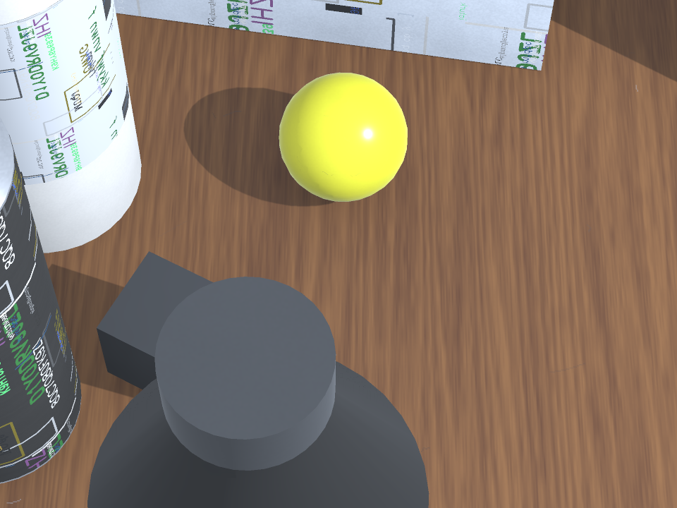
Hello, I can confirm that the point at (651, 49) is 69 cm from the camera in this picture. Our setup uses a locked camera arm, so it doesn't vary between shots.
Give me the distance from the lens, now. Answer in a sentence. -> The distance between the lens and the point at (651, 49) is 69 cm.
